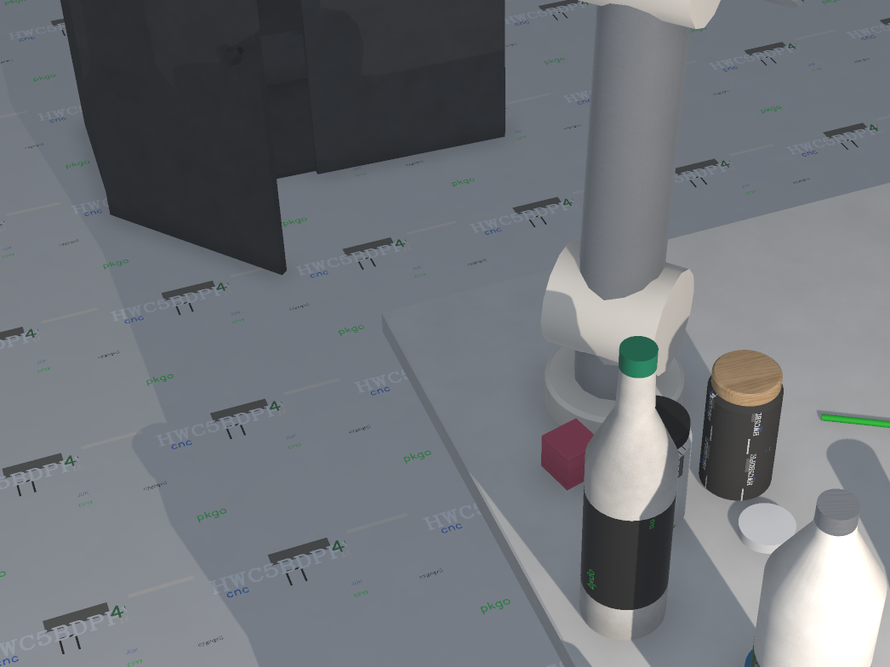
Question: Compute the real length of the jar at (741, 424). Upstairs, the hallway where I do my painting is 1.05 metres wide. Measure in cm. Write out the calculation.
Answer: Distance from the camera ≈ 157.8 cm
Opposite edges: (734, 499), (749, 349)
Size in pixels = √((749 - 734)² + (499 - 349)²) = 151 px
Focal length ≈ 1720 px
Actual size = distance from the camera × size in pixels / focal length = 157.8 × 151 / 1720 = 13.9 cm
